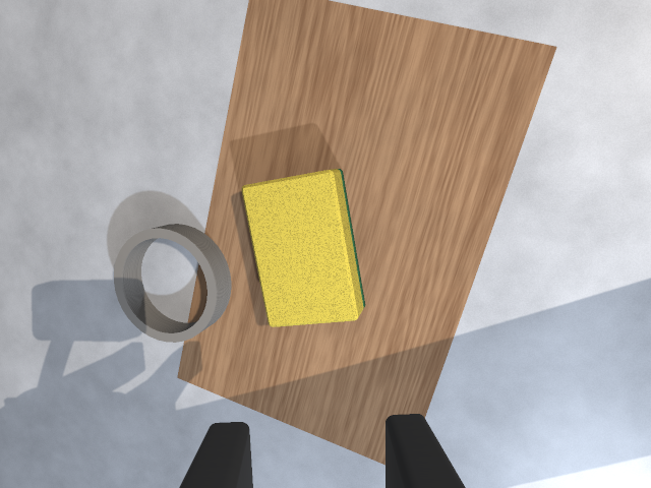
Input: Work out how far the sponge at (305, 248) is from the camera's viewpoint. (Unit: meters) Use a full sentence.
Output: The z-distance from the camera to the sponge at (305, 248) is 0.314m.
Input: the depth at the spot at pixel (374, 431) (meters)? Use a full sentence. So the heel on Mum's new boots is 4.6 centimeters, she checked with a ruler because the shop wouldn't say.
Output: The spot at pixel (374, 431) has a depth from the camera of 0.357m.
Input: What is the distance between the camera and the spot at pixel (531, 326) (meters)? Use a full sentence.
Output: Relative to the camera, the spot at pixel (531, 326) sits at a depth of 0.311m.
